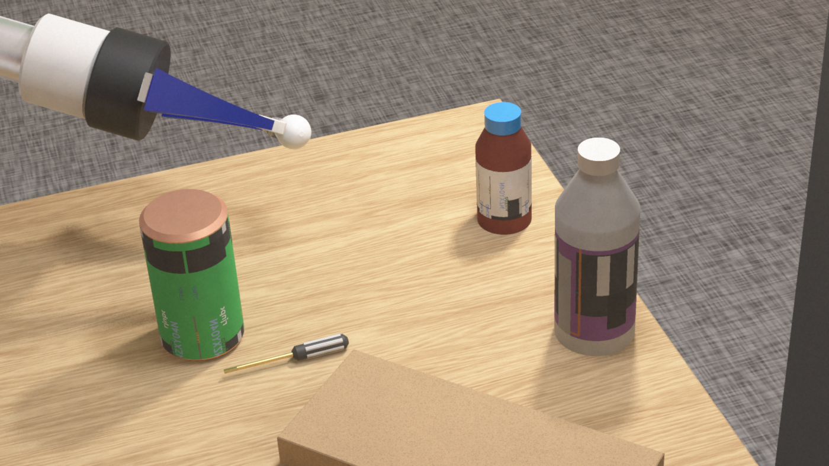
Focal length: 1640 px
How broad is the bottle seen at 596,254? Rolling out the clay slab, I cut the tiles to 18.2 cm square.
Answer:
Approx. 6.1 cm.
